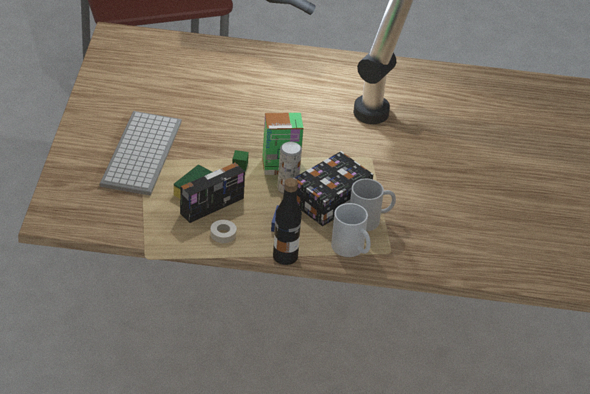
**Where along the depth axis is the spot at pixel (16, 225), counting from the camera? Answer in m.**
About 4.64 metres

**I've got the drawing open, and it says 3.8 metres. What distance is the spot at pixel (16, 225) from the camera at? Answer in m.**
3.8 metres

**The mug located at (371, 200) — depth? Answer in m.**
About 2.97 metres

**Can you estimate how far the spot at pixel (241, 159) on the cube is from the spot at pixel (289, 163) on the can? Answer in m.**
About 0.13 metres

